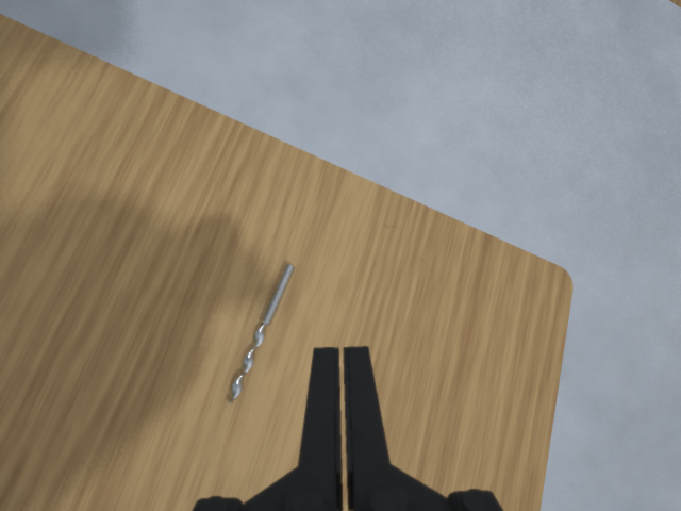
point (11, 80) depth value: 231 mm
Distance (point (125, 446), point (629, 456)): 248 mm
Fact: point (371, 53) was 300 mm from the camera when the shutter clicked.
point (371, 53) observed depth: 300 mm
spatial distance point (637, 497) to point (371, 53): 274 mm
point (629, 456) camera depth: 291 mm
